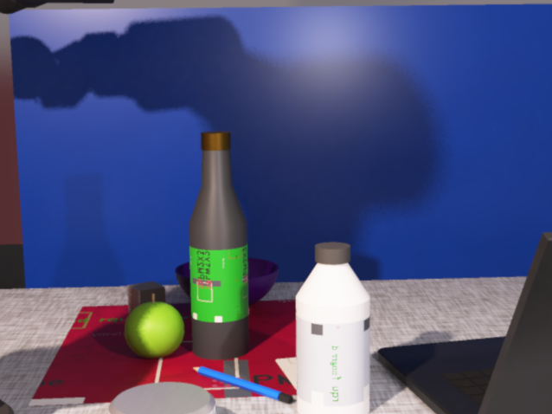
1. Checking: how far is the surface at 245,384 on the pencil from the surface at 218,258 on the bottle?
about 136 mm
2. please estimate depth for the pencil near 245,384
about 805 mm
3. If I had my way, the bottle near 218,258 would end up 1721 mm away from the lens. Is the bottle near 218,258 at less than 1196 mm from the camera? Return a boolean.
true
